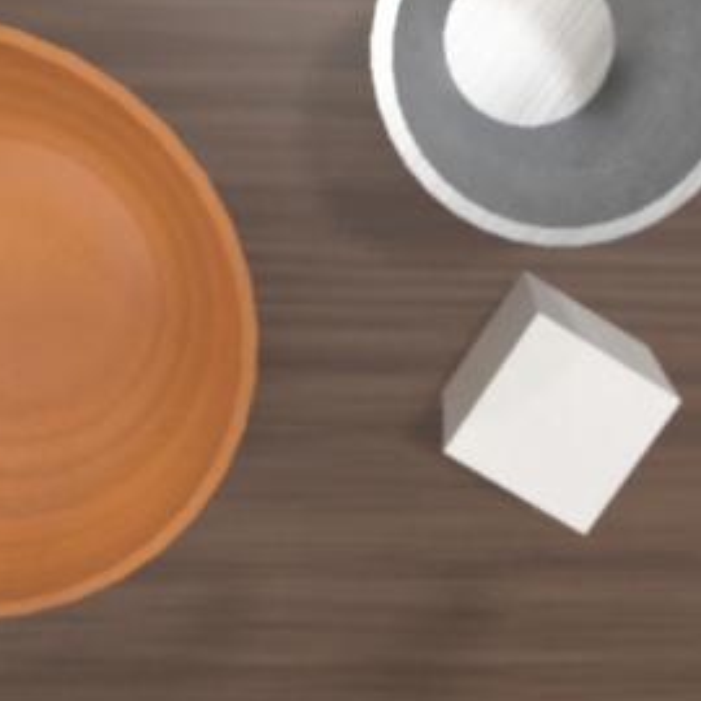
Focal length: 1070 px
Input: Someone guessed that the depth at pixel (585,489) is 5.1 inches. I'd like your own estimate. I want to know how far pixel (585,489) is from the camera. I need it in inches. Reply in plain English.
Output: The depth is 9.5 inches.
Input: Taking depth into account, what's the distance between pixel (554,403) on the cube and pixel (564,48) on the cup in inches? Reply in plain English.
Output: That's roughly 3.3 inches.
